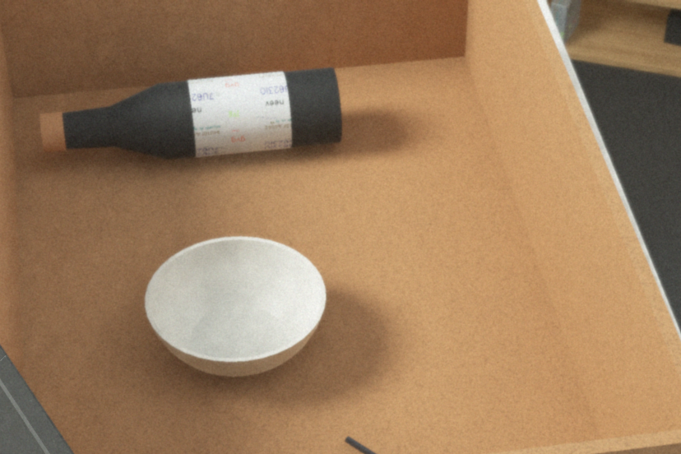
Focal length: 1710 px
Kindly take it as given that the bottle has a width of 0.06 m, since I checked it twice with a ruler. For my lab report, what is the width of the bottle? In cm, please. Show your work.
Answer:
True size ≈ 6.0 cm (given)
There's nothing to calculate: the width is 6.0 cm.
